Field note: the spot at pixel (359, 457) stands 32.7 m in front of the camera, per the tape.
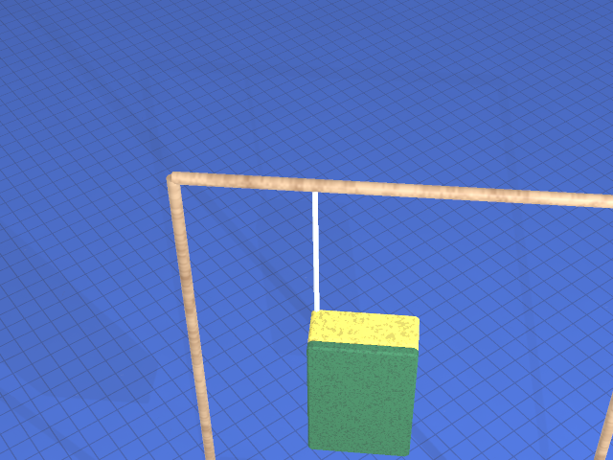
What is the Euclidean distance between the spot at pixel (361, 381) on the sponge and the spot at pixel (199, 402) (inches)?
4.6 inches
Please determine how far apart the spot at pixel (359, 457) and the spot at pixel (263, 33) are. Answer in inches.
24.5 inches
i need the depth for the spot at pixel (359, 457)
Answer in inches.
That 32.7 m doesn't fit this picture. I'd estimate 32.7 inches.
